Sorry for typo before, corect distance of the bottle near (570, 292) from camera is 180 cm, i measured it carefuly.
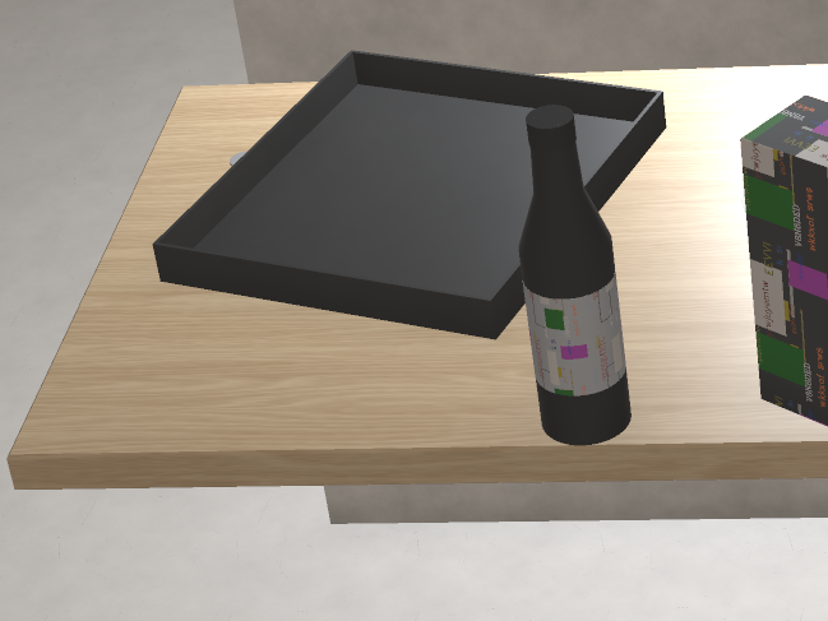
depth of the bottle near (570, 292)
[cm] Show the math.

Distance from the camera ≈ 180.0 cm (given)
Answer: 180.0 cm
